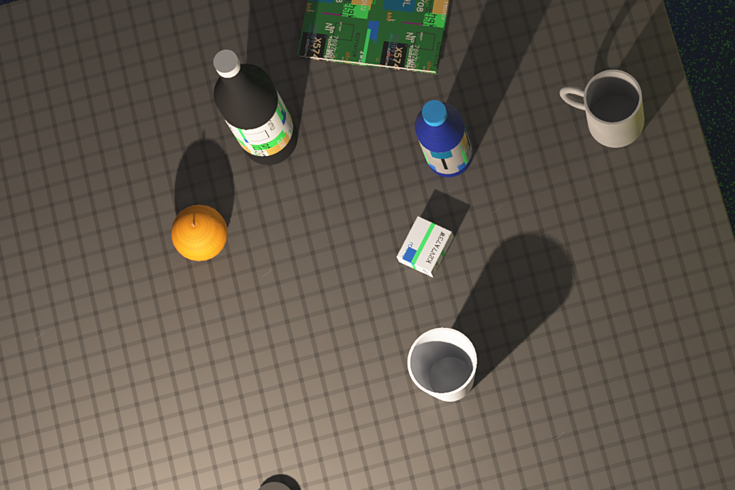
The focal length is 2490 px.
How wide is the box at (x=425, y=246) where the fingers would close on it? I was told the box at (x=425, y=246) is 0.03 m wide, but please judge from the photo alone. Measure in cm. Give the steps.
Depth ≈ 321.9 cm
Edges: (407, 237), (443, 255)
Size in the image = √((443 - 407)² + (255 - 237)²) = 40 px
Actual size = depth · size in the image / focal length = 321.9 · 40 / 2490 = 5.2 cm
